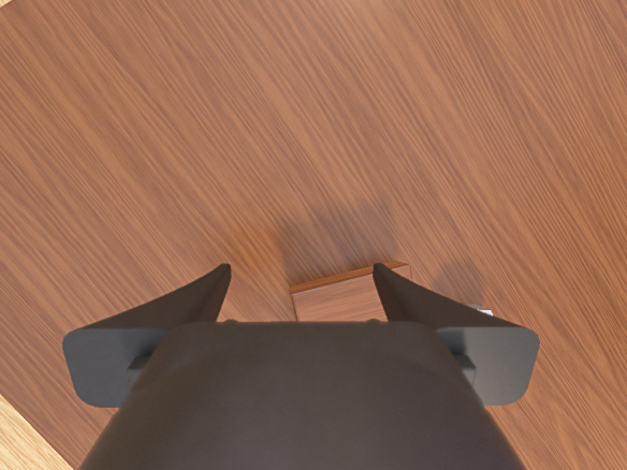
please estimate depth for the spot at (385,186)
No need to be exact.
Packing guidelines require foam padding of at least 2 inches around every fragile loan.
Approx. 11 inches
